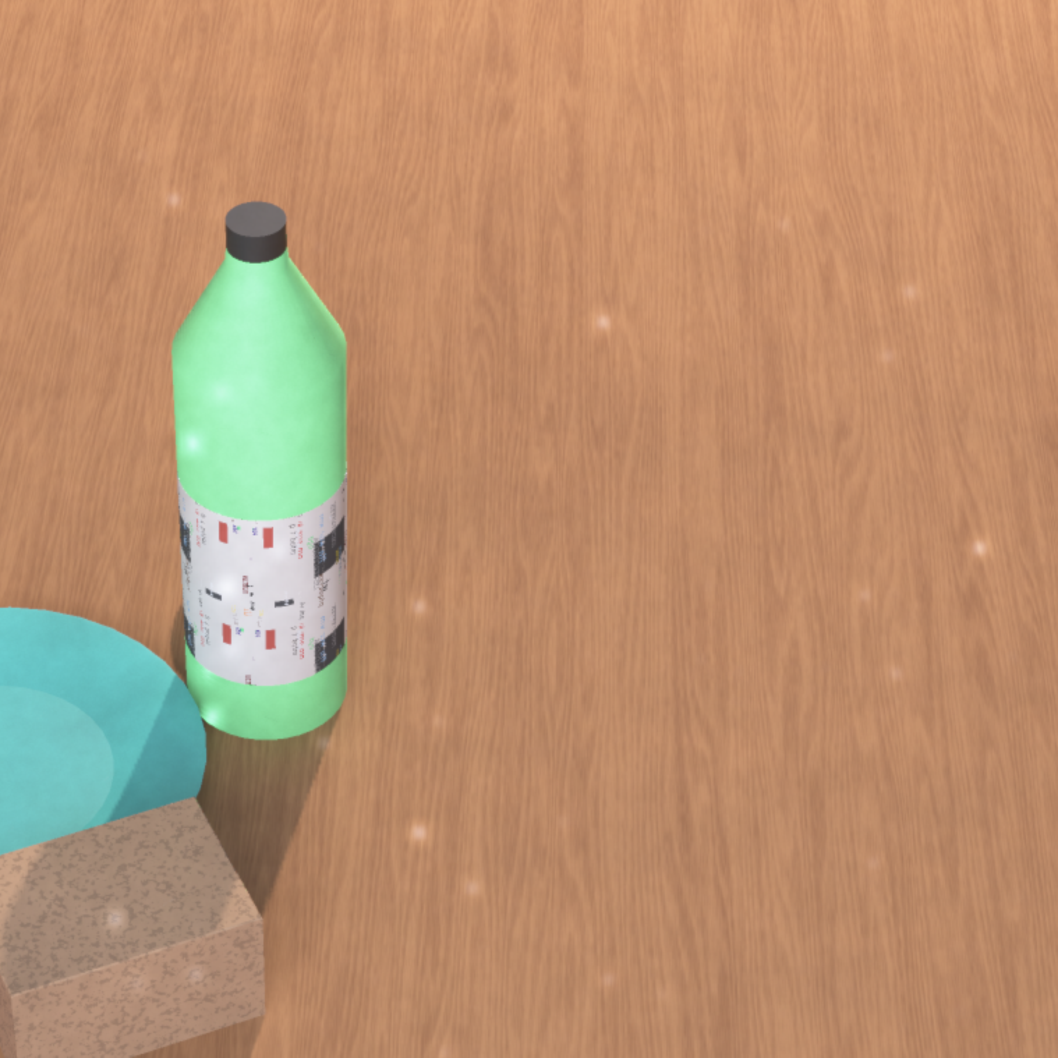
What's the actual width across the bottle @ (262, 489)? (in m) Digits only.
0.09

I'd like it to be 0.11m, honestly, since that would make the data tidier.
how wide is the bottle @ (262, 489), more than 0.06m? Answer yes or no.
Yes.

